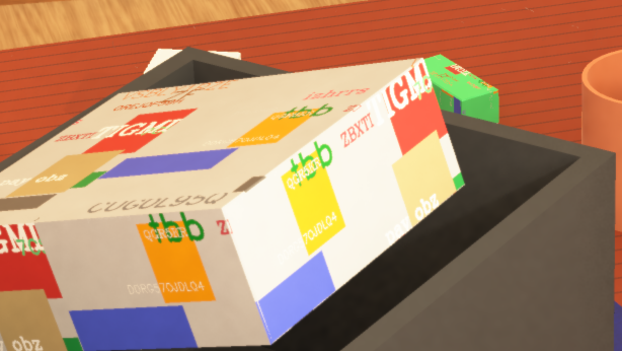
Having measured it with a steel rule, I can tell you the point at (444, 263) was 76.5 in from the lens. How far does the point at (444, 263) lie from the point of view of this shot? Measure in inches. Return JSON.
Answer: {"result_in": 76.5}
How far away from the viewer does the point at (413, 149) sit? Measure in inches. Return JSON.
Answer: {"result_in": 69}
